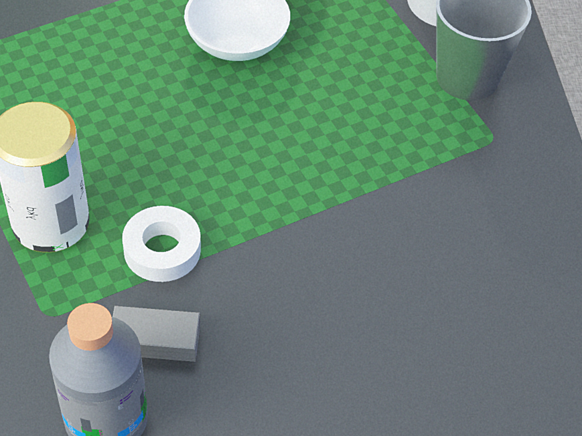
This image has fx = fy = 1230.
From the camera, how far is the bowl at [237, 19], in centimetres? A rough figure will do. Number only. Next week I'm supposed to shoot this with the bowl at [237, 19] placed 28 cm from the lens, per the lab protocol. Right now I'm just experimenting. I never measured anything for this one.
120
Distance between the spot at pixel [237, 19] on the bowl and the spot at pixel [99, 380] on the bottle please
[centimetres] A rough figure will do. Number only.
48
